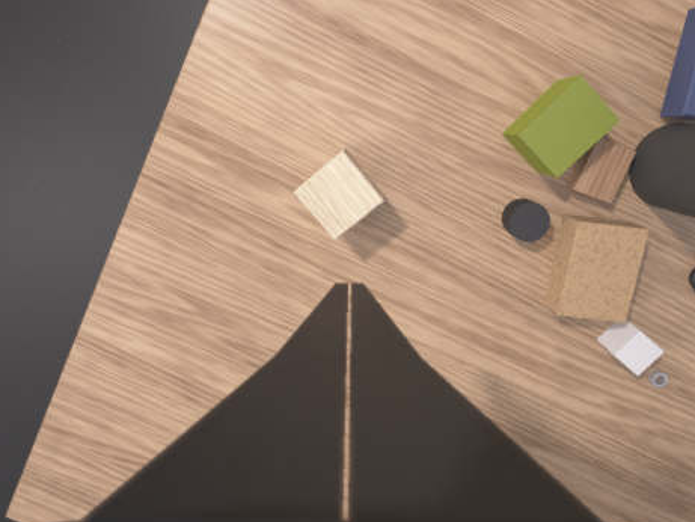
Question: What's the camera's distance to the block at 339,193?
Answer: 32.2 cm

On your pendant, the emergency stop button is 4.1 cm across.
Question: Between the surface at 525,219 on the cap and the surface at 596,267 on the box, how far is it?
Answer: 6.5 cm

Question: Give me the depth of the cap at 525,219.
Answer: 34.6 cm

